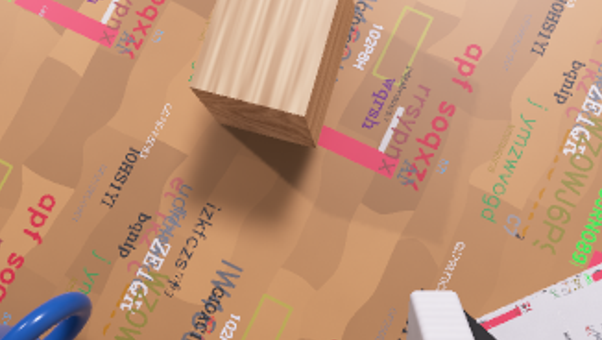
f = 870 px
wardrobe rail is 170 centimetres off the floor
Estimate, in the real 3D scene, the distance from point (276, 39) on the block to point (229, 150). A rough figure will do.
8 centimetres
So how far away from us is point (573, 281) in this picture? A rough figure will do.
38 centimetres
